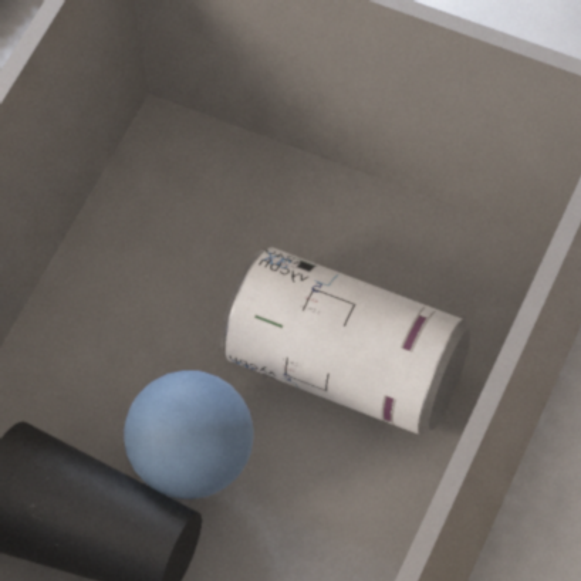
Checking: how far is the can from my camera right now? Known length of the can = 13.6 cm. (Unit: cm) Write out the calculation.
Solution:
Actual span: about 13.6 cm, as given
Edges: (230, 297), (456, 382)
Span in the image = sqrt((456 - 230)^2 + (382 - 297)^2) = 241 px
Focal length: about 2230 px
Distance = focal length * actual span / span in the image = 2230 * 13.6 / 241 = 125.8 cm
